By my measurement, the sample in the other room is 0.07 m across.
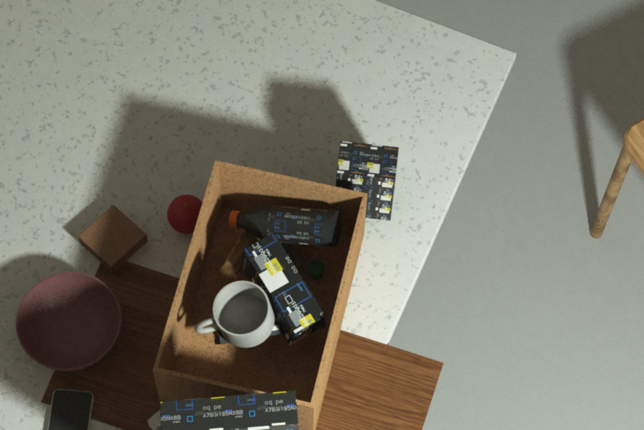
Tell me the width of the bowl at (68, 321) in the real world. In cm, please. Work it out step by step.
Depth ≈ 275.8 cm
Opposite edges: (31, 358), (105, 284)
Span in pixels = sqrt((105 - 31)^2 + (358 - 284)^2) = 105 px
Focal length ≈ 1650 px
Actual span = depth * span in pixels / focal length = 275.8 * 105 / 1650 = 17.6 cm
